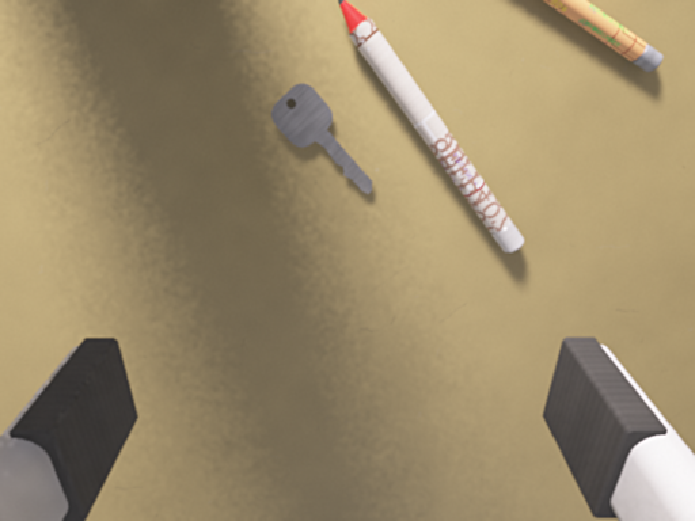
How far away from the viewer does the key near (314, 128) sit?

~0.2 m

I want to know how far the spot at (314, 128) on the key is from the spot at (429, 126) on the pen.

~0.049 m

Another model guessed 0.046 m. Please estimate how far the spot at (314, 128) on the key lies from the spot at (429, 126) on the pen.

~0.049 m

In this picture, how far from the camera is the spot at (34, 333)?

~0.214 m

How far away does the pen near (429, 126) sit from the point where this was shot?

~0.198 m

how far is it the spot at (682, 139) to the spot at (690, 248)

~0.057 m

